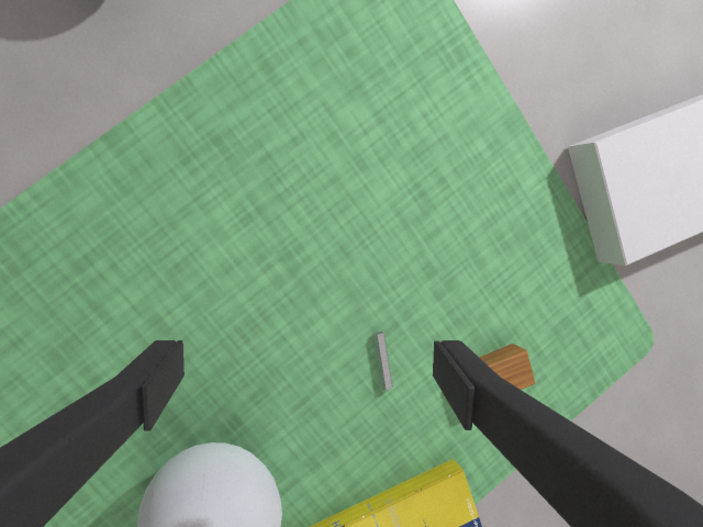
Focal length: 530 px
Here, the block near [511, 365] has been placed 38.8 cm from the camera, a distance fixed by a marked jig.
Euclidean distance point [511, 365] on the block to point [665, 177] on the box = 17.5 cm.
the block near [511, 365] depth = 38.8 cm.
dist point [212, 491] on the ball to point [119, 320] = 12.4 cm.
